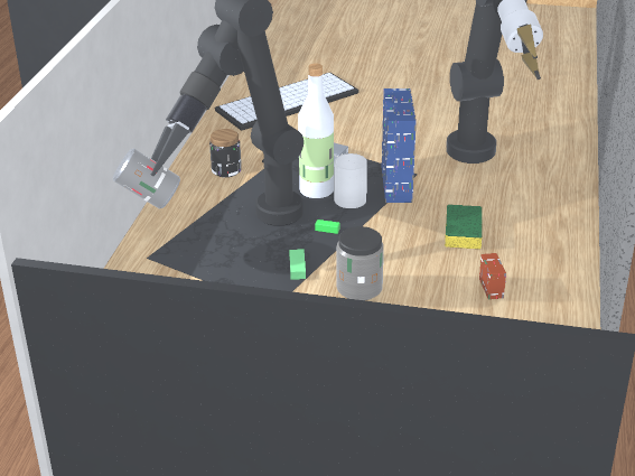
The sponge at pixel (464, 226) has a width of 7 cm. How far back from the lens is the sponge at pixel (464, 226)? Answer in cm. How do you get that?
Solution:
True size ~ 7.0 cm, as given
Opposite edges: (445, 225), (481, 227)
Size in the image = sqrt((481 - 445)**2 + (227 - 225)**2) = 36 px
Focal length ~ 1070 px
Depth = focal length * true size / size in the image = 1070 * 7.0 / 36 = 208.1 cm
